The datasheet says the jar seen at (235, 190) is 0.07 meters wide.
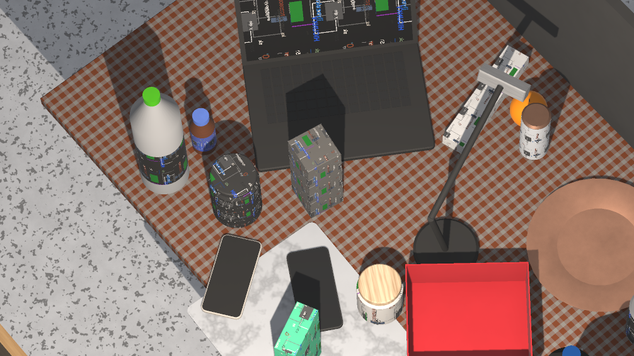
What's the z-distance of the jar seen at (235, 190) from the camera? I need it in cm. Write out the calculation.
Physical size ≈ 7.0 cm (from the question)
Edge pixels: (211, 194), (259, 187)
Apparent size = √((259 − 211)² + (194 − 187)²) = 49 px
Focal length ≈ 2890 px
Depth = focal length × physical size / apparent size = 2890 × 7.0 / 49 = 412.9 cm
